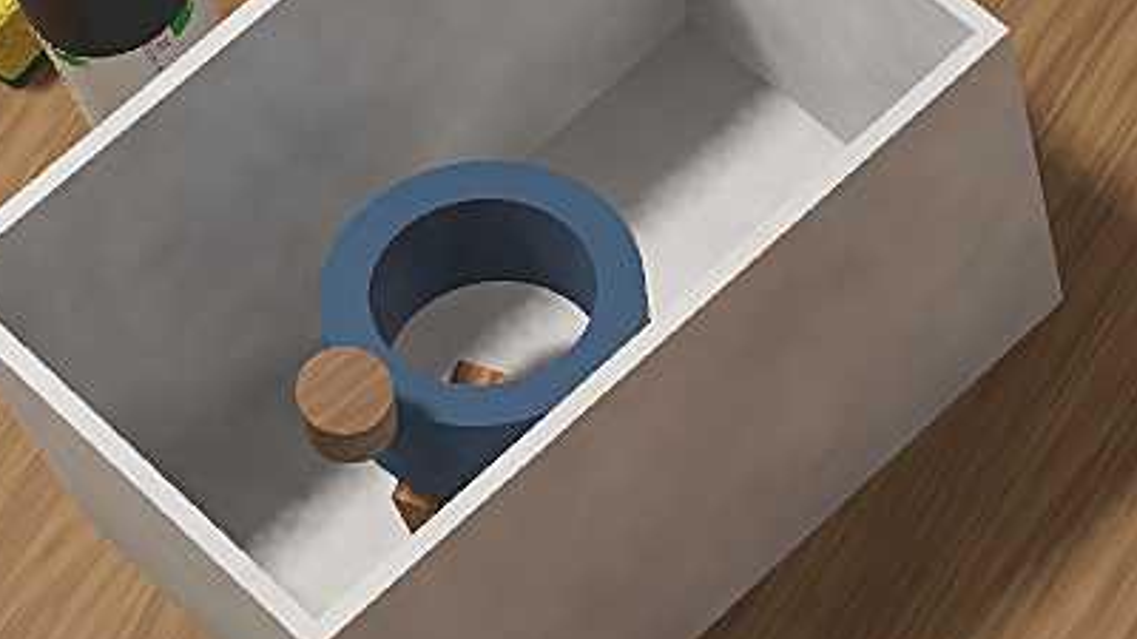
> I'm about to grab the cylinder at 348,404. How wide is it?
Approximately 3 cm.
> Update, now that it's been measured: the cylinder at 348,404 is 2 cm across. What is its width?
2 cm
